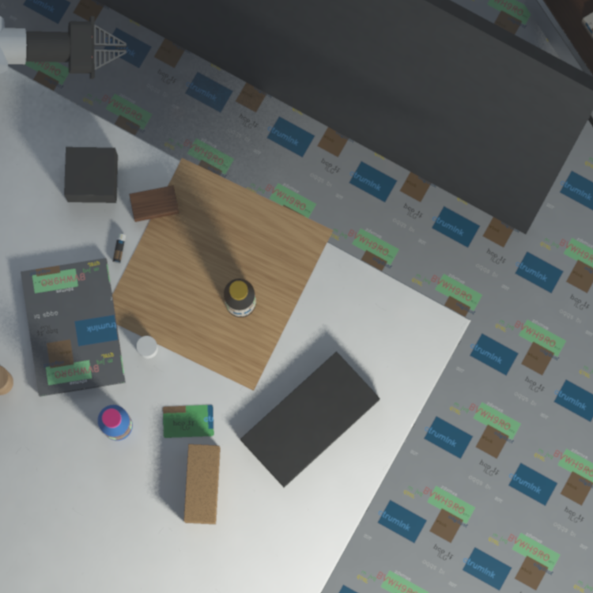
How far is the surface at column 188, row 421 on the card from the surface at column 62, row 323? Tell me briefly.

The distance is about 0.27m.

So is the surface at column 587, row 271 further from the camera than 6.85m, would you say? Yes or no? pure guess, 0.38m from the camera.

No

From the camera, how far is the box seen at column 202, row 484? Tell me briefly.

Maybe 3.65m.

